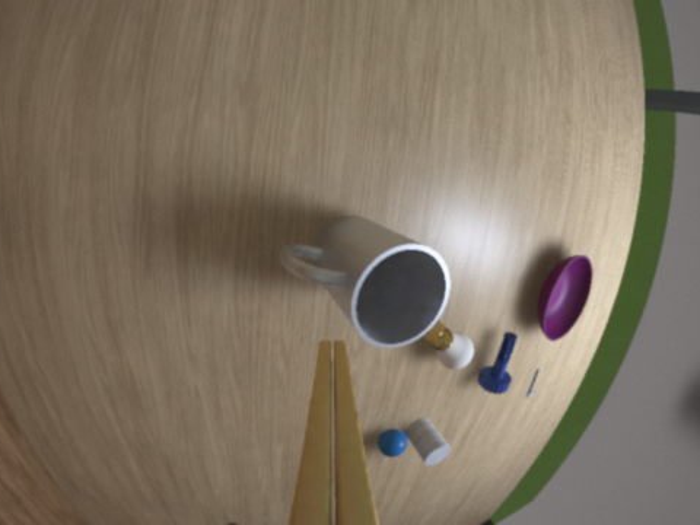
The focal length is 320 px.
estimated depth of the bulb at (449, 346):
323 mm
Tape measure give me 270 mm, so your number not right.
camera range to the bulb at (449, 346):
270 mm
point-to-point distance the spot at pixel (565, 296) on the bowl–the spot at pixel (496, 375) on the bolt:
156 mm
